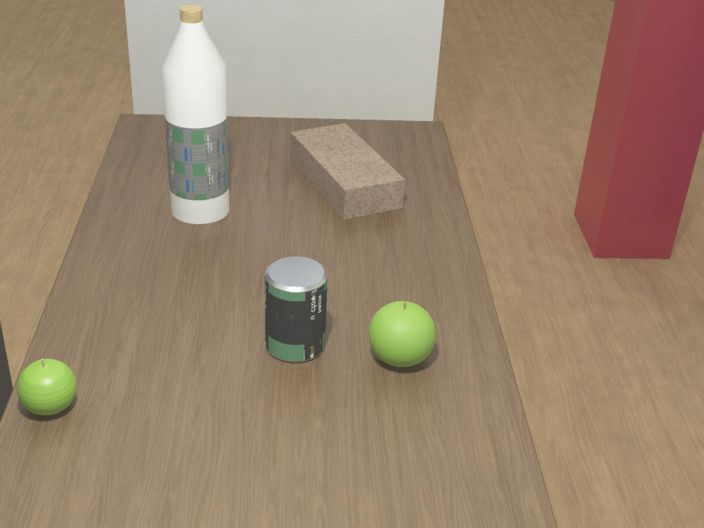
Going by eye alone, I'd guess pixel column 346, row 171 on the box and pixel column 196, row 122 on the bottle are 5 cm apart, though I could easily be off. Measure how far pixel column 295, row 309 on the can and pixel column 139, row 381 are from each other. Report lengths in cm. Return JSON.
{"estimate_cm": 20.2}
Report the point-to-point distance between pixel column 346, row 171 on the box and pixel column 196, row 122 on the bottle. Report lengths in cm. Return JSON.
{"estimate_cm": 25.7}
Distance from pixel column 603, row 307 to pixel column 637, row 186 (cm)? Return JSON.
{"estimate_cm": 34.3}
